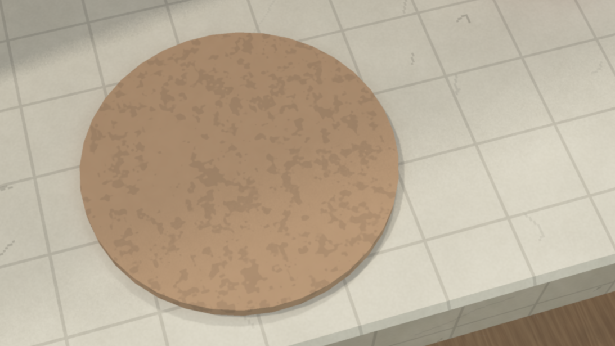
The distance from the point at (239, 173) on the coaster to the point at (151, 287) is 4.1 cm.
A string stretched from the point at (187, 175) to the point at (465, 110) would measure 8.4 cm.
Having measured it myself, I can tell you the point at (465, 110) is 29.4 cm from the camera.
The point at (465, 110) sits 29.4 cm from the camera.
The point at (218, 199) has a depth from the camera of 27.4 cm.
